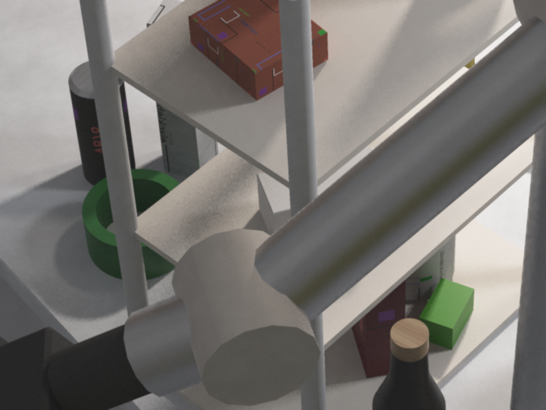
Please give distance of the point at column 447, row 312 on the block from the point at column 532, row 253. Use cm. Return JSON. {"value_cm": 48}
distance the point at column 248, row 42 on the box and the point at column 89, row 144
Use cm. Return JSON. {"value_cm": 47}
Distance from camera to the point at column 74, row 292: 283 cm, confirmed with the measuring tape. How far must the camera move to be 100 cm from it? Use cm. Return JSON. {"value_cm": 183}
